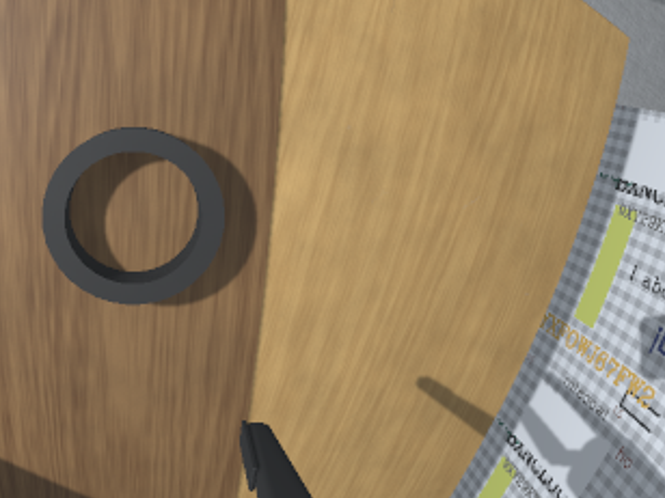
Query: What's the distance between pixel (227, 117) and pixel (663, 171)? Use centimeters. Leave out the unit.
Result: 49.2
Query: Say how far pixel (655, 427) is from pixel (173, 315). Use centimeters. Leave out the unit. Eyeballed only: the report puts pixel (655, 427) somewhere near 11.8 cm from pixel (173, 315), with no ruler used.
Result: 47.3
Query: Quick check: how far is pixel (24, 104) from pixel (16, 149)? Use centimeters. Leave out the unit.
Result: 2.7
